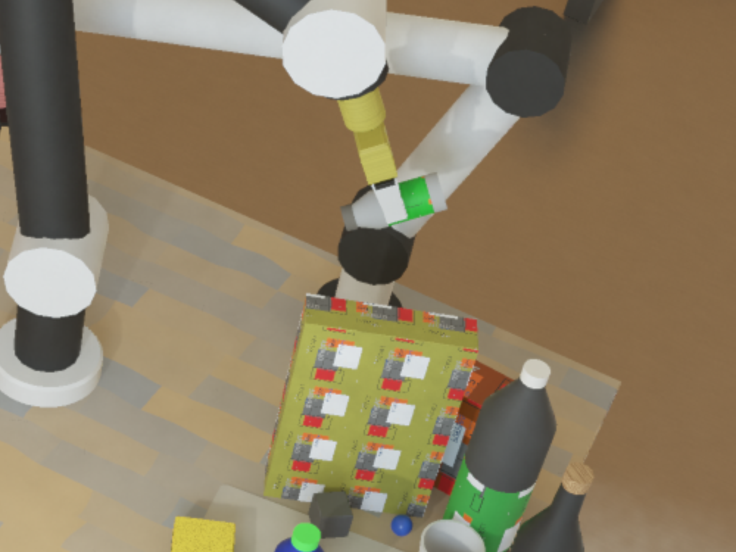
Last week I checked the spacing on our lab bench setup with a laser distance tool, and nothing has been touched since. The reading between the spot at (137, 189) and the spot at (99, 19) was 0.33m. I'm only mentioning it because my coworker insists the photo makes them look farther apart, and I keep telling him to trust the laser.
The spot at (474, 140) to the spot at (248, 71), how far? Around 1.4m
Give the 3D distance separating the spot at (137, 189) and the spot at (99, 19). 0.33m
